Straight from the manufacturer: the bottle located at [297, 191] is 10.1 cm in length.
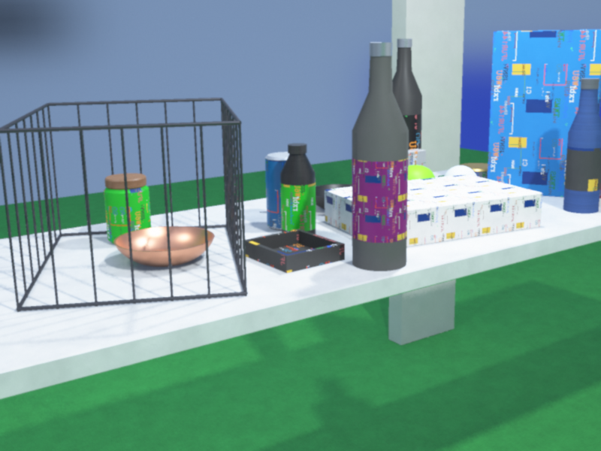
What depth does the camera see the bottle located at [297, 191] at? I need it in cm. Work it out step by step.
Physical size = 10.1 cm, as given
Edge pixels: (297, 143), (298, 228)
Size in the image = √((298 - 297)² + (228 - 143)²) = 85 px
Focal length ≈ 770 px
Distance from the camera = focal length × physical size / size in the image = 770 × 10.1 / 85 = 91.5 cm
